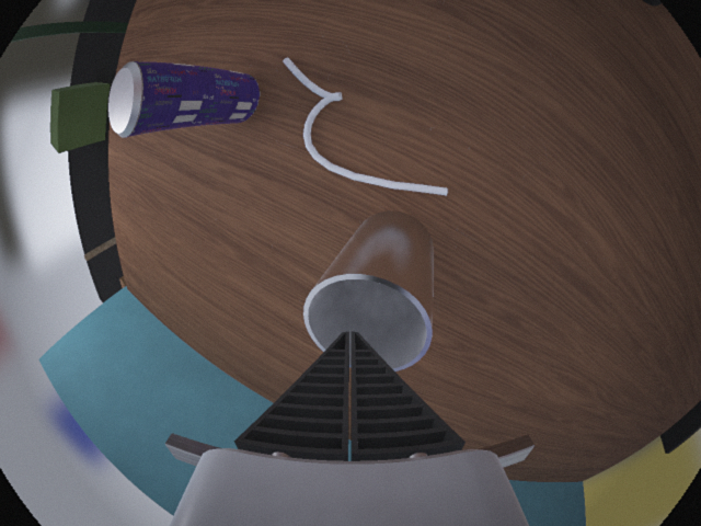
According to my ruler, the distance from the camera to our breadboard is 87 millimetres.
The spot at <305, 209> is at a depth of 241 millimetres.
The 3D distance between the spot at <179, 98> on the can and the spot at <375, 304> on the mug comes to 224 millimetres.
